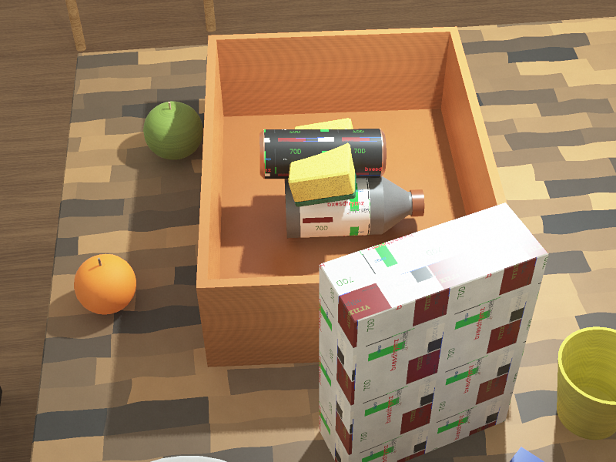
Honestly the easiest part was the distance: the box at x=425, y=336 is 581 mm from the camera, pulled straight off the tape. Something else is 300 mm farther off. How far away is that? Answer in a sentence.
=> Going by the figure you gave, it's 881 mm.
